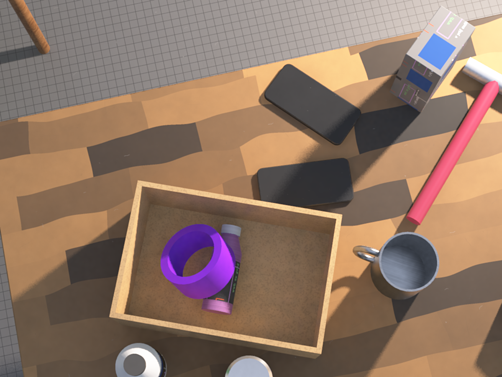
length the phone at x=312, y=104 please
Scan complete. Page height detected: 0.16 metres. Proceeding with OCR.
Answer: about 0.15 metres
